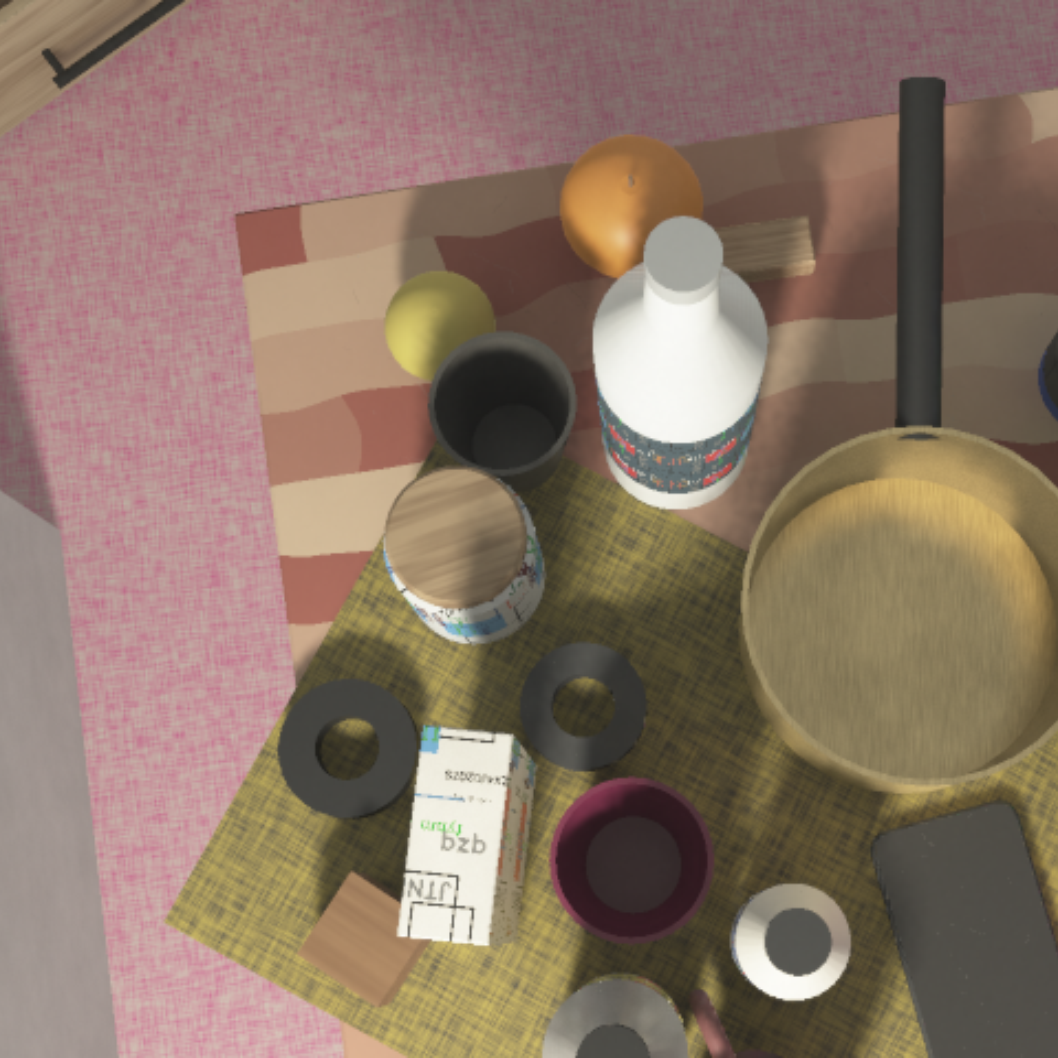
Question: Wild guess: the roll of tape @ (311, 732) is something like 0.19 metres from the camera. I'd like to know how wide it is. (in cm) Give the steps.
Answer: Depth ~ 103.0 cm
Edge pixels: (299, 700), (397, 799)
Apparent span = sqrt((397 - 299)**2 + (799 - 700)**2) = 139 px
Focal length ~ 2070 px
Physical span = depth * apparent span / focal length = 103.0 * 139 / 2070 = 6.9 cm
